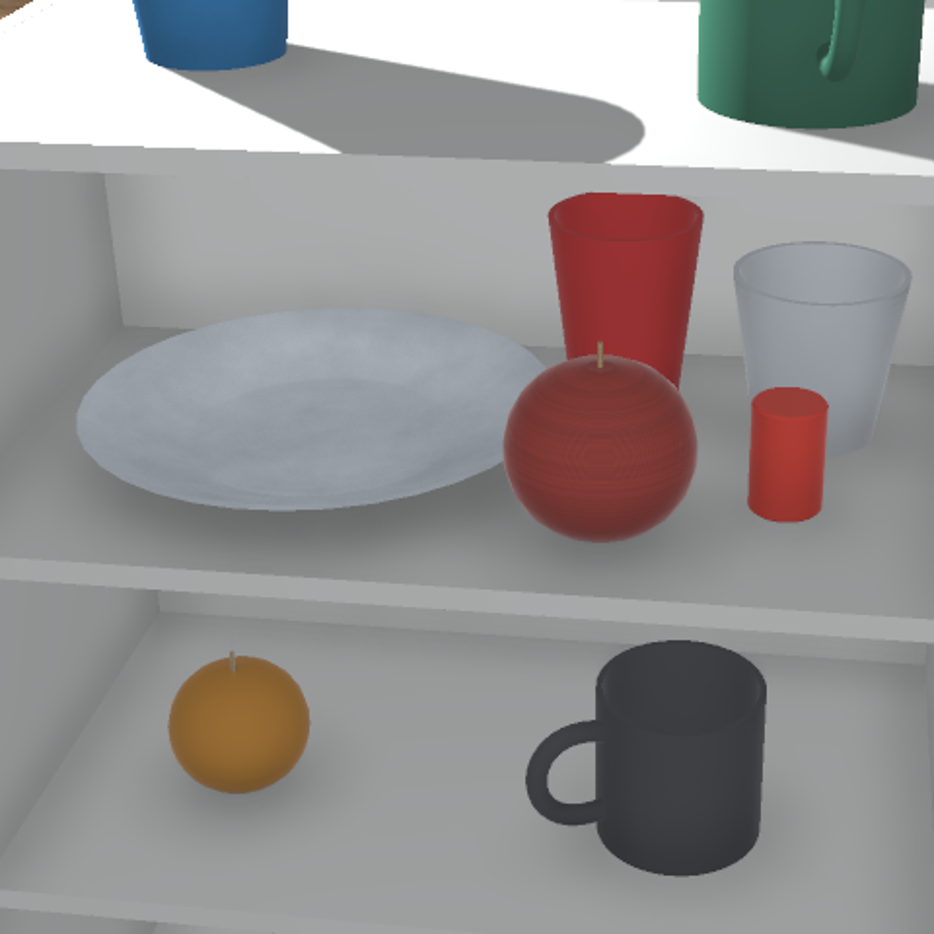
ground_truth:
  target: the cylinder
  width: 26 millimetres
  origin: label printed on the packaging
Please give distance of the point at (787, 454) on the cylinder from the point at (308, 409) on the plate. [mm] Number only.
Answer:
205
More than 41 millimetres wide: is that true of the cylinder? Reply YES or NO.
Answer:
NO
